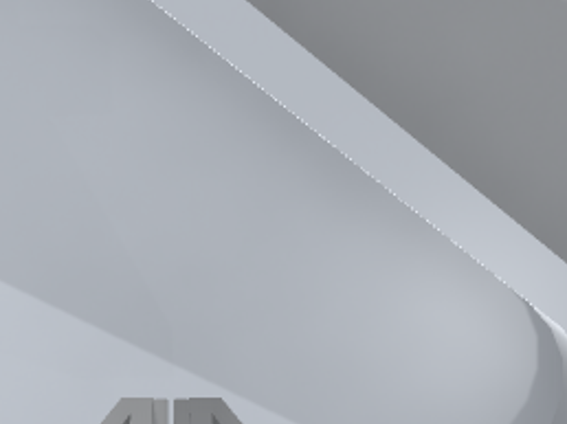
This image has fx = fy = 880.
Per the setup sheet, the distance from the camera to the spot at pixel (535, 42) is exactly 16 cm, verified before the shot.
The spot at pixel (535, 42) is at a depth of 16 cm.
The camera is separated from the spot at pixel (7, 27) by 14 cm.
